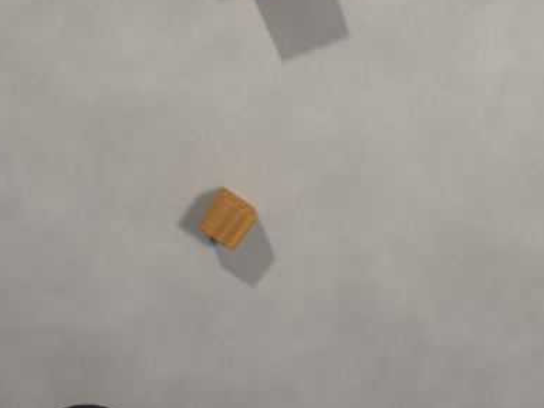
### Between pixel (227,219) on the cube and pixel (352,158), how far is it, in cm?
Approximately 9.6 centimetres.

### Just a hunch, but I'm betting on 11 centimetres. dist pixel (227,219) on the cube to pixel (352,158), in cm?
Approximately 9.6 centimetres.

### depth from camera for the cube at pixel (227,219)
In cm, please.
Approximately 34.2 centimetres.

